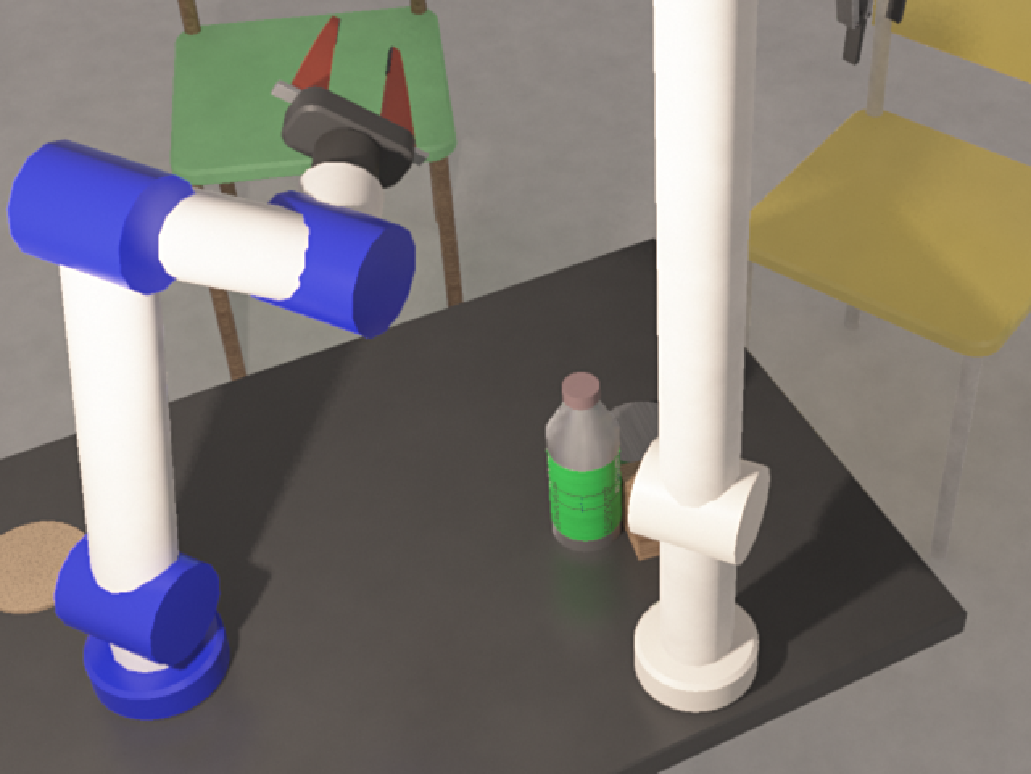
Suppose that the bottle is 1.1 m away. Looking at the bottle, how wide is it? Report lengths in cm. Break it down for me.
Depth = 110.0 cm (as stated)
Edges: (549, 462), (619, 461)
Apparent span = √((619 − 549)² + (462 − 461)²) = 70 px
Focal length ≈ 1710 px
Real span = depth × apparent span ÷ focal length = 110.0 × 70 ÷ 1710 = 4.5 cm
